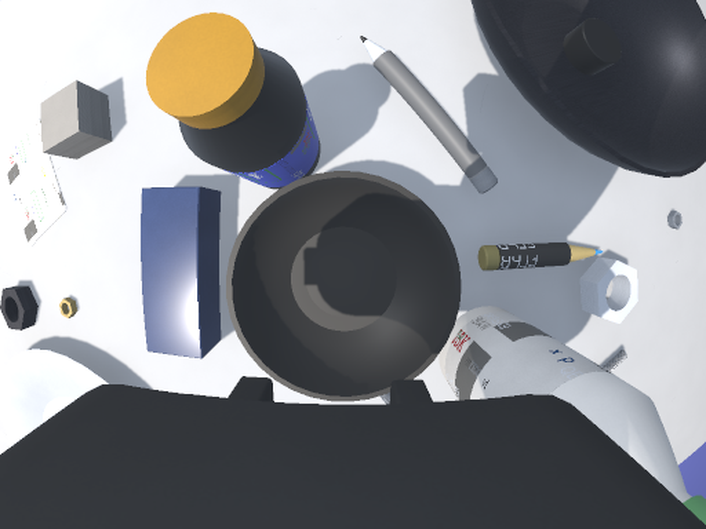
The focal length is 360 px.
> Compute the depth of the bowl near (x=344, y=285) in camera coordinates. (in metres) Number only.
0.201
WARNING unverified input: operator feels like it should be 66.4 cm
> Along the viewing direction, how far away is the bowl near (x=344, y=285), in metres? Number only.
0.201
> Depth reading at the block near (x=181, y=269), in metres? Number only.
0.169
